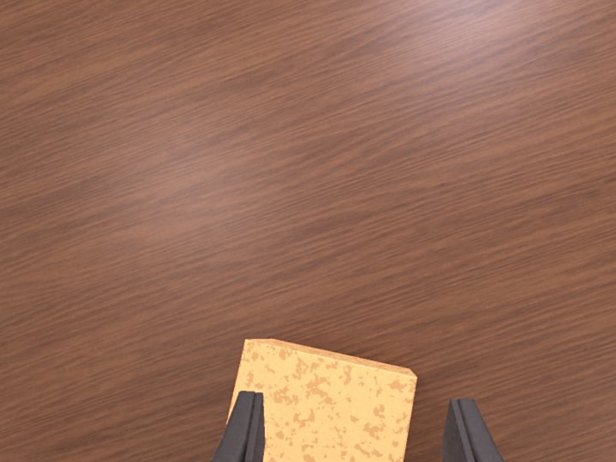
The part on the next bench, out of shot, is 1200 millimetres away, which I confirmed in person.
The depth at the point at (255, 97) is 367 millimetres.
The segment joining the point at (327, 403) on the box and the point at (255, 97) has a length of 218 millimetres.
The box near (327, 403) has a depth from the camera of 253 millimetres.
